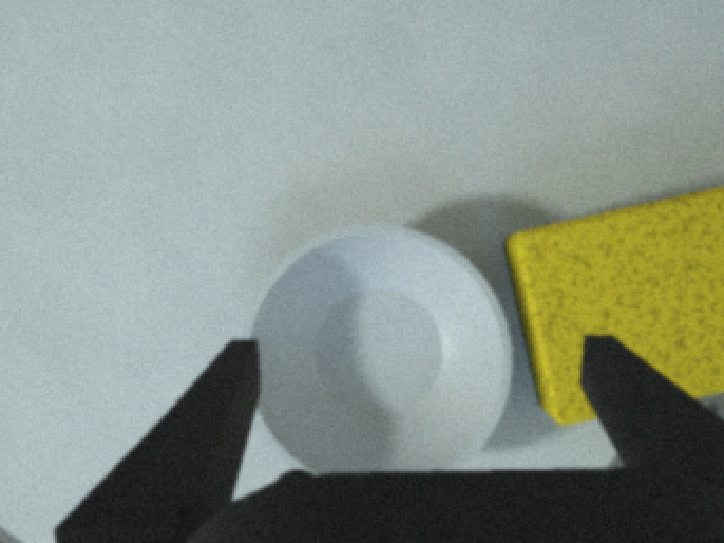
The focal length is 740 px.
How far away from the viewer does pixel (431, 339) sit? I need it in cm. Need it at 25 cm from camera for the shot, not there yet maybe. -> 28.5 cm from the camera.
